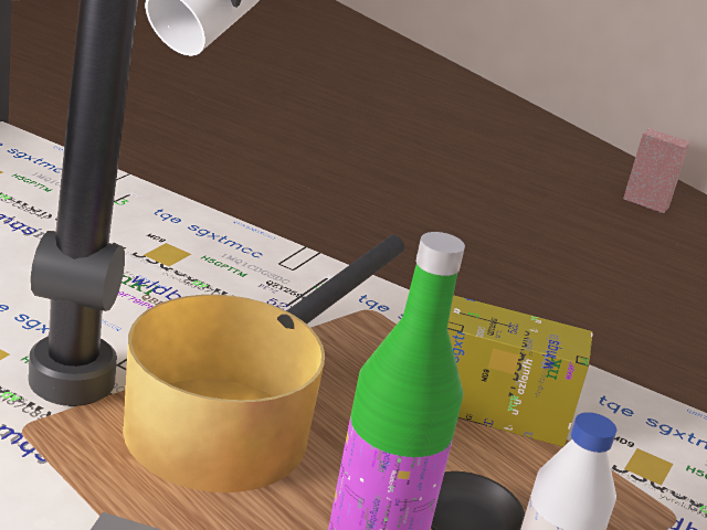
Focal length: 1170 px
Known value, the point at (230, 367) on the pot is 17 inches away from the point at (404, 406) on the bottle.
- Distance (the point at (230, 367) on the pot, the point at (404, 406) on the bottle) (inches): 17
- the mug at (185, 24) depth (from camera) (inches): 62.4
